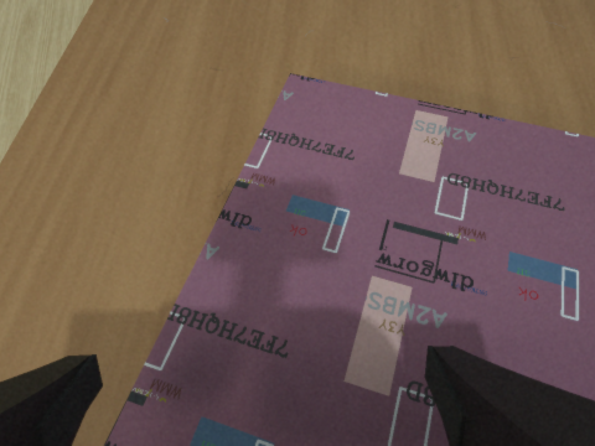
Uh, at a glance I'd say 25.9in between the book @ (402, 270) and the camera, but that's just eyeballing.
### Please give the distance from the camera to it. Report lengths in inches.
Approximately 5in.

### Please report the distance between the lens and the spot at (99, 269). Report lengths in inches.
Roughly 6.1in.

